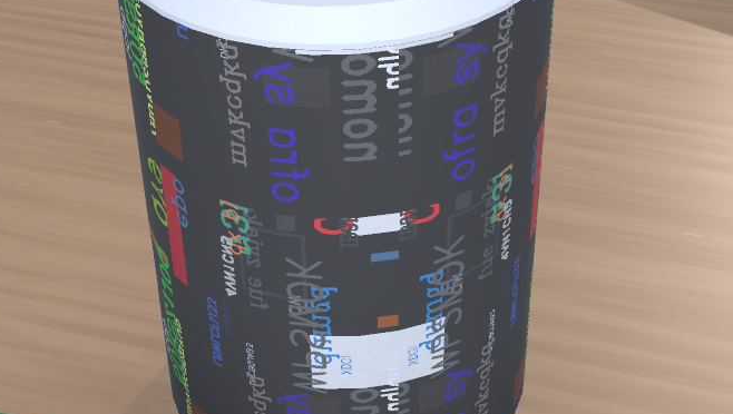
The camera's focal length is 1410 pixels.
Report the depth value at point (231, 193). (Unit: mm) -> 228 millimetres.
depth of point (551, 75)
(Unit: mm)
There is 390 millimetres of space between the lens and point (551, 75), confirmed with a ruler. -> 390 millimetres.
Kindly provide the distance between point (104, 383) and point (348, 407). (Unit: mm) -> 71 millimetres.
